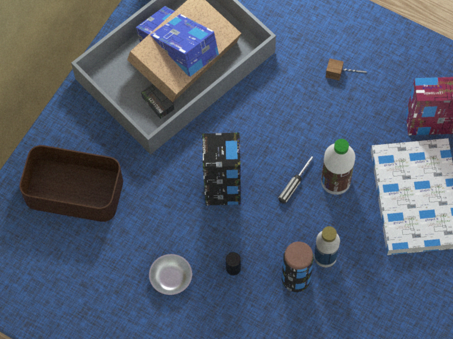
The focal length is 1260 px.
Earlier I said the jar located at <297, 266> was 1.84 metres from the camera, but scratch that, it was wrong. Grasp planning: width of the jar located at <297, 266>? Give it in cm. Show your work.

Distance from the camera ~ 254.5 cm
Opposite edges: (282, 265), (312, 268)
Span in pixels = sqrt((312 - 282)**2 + (268 - 265)**2) = 30 px
Physical span = distance from the camera * span in pixels / focal length = 254.5 * 30 / 1260 = 6.1 cm
